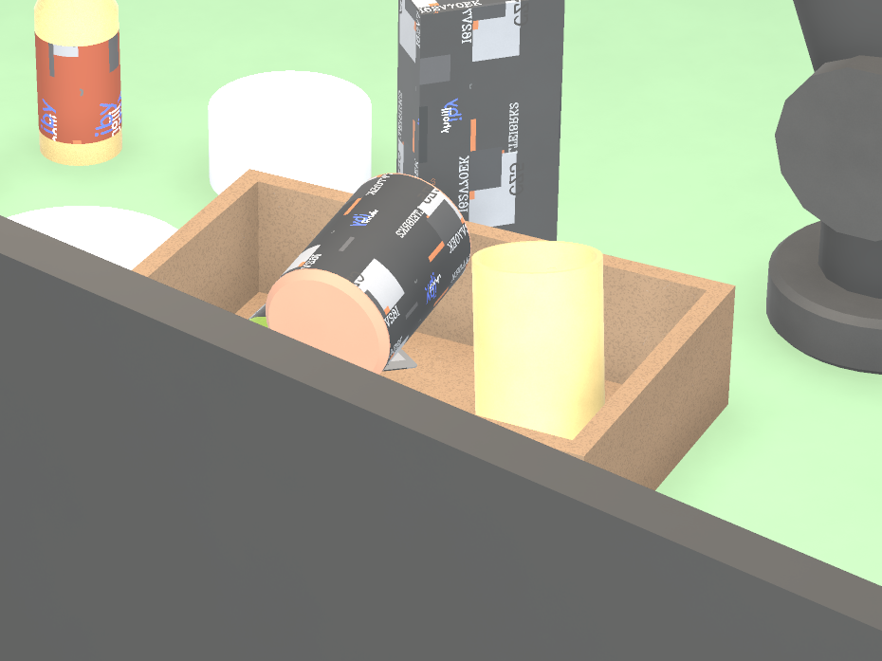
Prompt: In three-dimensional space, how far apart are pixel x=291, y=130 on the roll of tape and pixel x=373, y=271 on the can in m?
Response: approx. 0.37 meters

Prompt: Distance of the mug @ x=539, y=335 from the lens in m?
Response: approx. 2.06 meters

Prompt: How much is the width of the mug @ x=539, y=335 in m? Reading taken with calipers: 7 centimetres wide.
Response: 0.07 meters

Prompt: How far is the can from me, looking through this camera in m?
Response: approx. 2.16 meters

